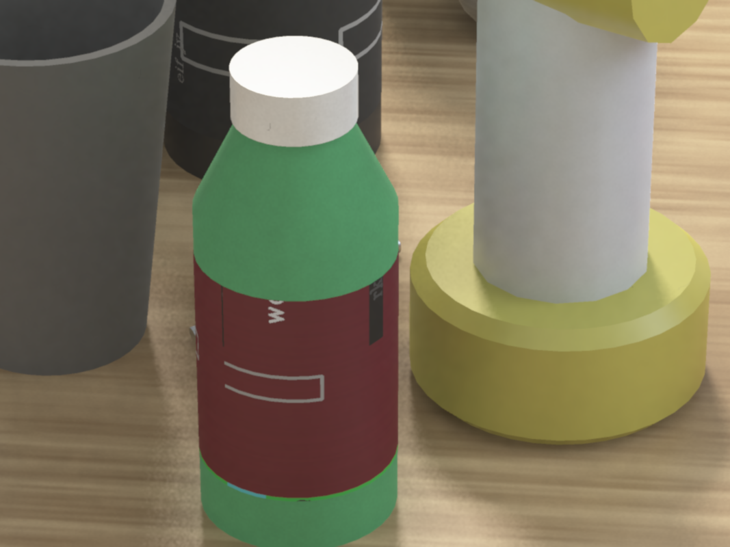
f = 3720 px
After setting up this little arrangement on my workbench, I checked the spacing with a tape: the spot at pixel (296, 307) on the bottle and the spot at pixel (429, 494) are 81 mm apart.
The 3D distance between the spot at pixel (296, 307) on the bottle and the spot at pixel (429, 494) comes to 81 mm.
